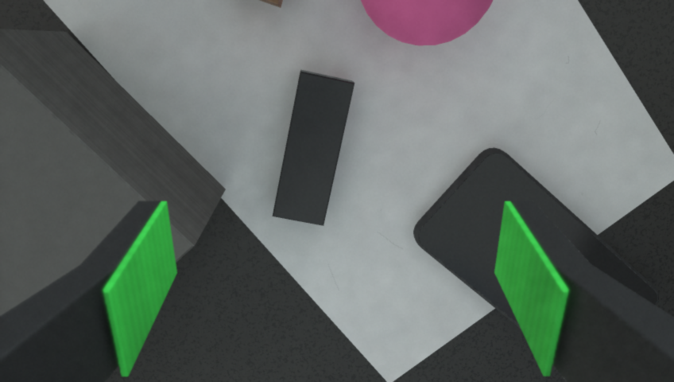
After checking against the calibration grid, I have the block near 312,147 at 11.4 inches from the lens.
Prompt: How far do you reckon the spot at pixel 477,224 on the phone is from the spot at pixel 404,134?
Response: approximately 2.7 inches

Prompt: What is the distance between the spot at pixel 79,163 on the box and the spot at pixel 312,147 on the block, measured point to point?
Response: approximately 4.6 inches

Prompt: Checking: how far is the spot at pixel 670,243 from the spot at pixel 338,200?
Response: approximately 8.2 inches

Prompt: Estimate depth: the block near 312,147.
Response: 11.4 inches

